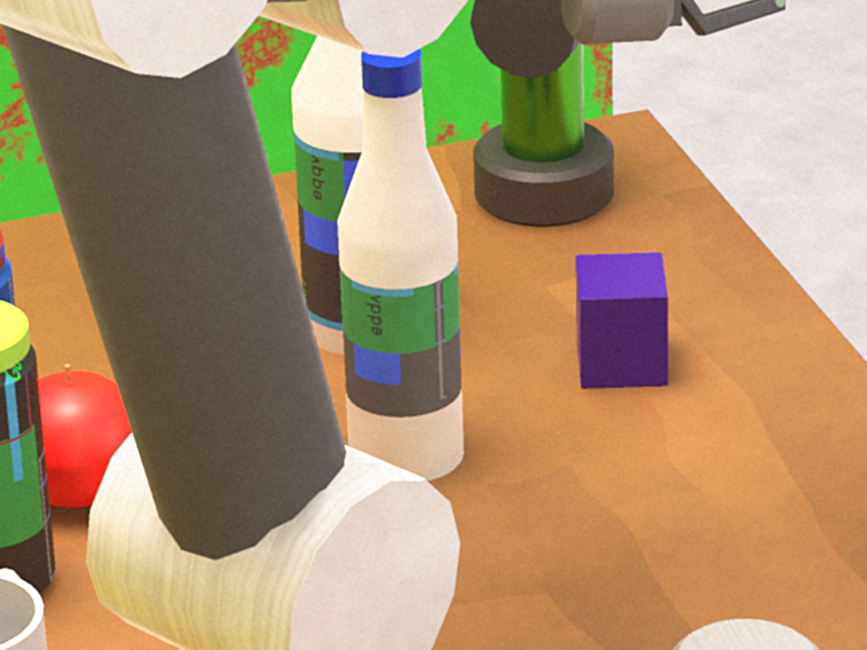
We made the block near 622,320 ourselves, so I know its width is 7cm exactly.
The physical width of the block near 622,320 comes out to 7cm.
